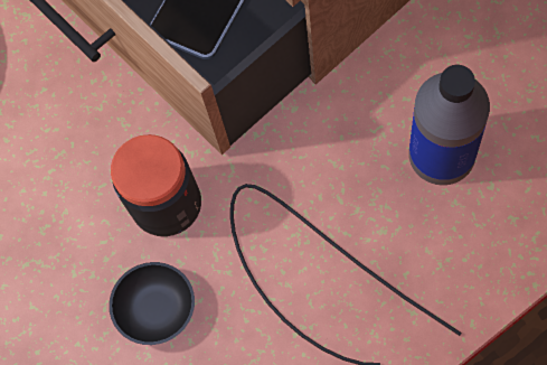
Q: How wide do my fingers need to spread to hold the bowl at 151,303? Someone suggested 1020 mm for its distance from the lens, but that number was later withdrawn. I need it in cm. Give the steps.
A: Distance ~ 92.3 cm
Edges: (110, 303), (194, 303)
Span in the image = 194 - 110 = 84 px
Focal length ~ 970 px
True span = distance * span in the image / focal length = 92.3 * 84 / 970 = 8.0 cm
